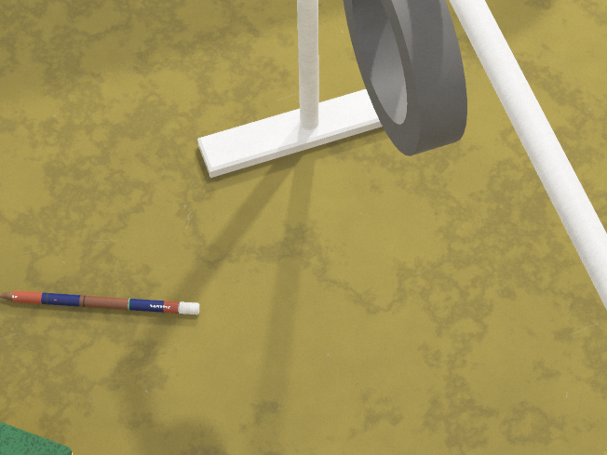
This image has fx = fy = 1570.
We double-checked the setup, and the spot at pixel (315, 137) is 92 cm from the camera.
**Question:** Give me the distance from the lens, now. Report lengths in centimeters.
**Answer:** 92 cm.

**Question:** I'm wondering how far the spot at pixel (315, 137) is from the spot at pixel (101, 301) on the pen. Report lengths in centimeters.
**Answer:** 15.9 cm.

